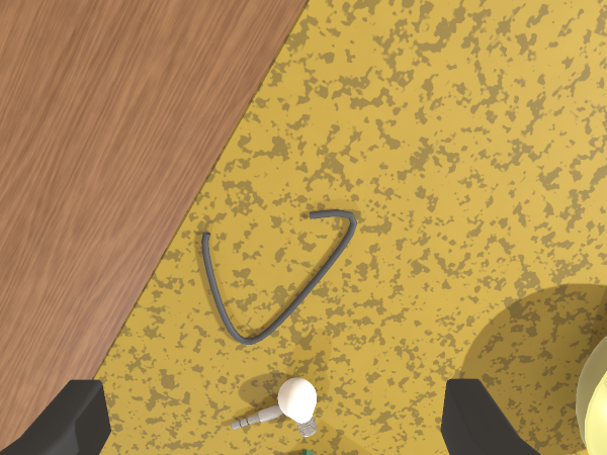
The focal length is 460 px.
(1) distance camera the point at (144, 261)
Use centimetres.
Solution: 135.1 centimetres or so.
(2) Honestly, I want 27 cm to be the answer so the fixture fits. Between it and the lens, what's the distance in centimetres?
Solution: It's about 135.1 centimetres away.
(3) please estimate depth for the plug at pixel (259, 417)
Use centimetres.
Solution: Depth: 43.1 centimetres.
